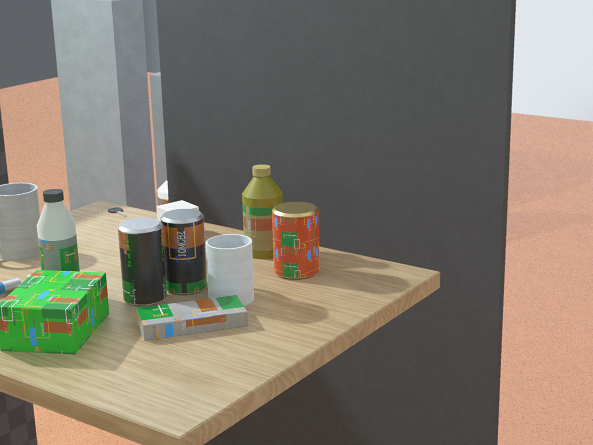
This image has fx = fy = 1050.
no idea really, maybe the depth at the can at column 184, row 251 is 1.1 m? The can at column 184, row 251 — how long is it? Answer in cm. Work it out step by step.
Depth: about 161.4 cm
Edges: (181, 208), (186, 295)
Size in the image = sqrt((186 - 181)^2 + (295 - 208)^2) = 87 px
True size = depth * size in the image / focal length = 161.4 * 87 / 1050 = 13.4 cm
